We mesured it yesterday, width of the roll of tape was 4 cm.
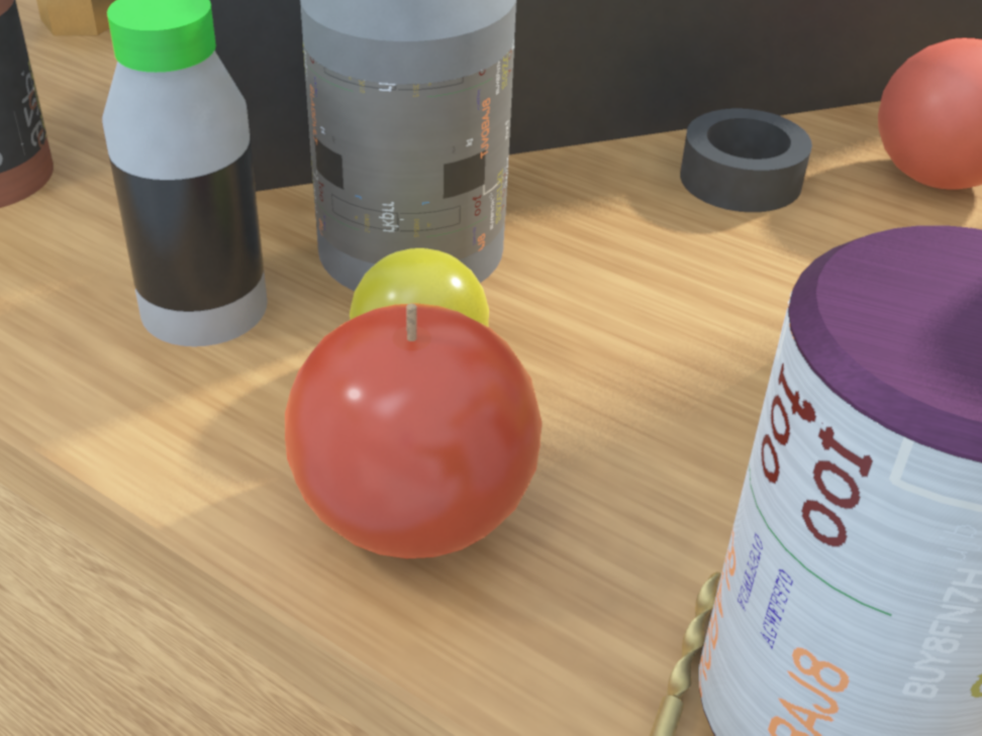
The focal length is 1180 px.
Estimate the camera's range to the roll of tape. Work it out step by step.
Real span = 4.0 cm (from the question)
Edges: (684, 150), (805, 170)
Apparent span = √((805 - 684)² + (170 - 150)²) = 123 px
Depth = focal length × real span / apparent span = 1180 × 4.0 / 123 = 38.4 cm
